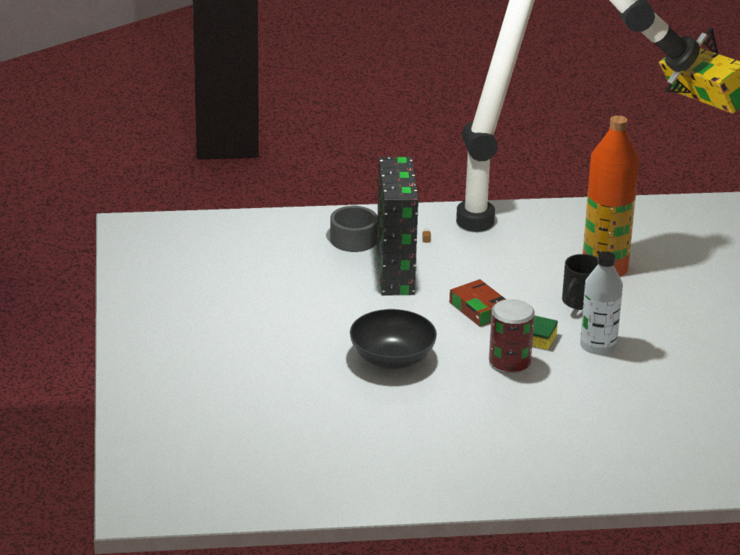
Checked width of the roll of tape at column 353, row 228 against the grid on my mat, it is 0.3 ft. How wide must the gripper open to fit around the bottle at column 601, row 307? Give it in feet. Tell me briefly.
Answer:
0.2 ft wide.
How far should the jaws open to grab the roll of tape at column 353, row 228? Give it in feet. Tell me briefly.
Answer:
0.3 ft
